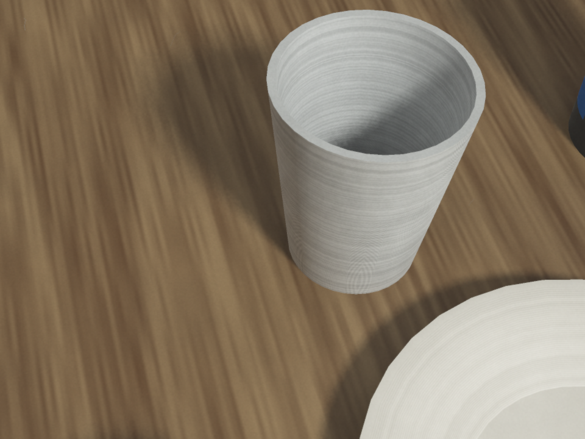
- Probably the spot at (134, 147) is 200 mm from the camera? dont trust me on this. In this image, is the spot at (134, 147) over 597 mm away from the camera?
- No.
